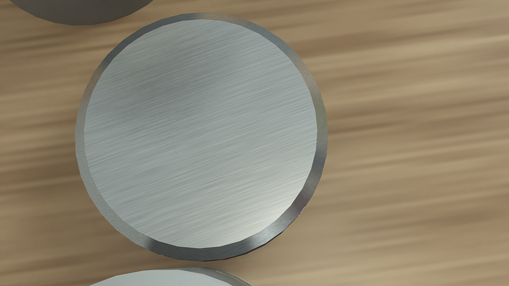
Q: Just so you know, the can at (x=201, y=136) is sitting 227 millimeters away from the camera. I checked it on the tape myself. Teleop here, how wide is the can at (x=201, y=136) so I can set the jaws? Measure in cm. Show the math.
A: Depth ≈ 22.7 cm (given)
Endpoints: (75, 126), (327, 147)
Size in the image = √((327 - 75)² + (147 - 126)²) = 253 px
Focal length ≈ 680 px
Physical size = depth · size in the image / focal length = 22.7 · 253 / 680 = 8.4 cm
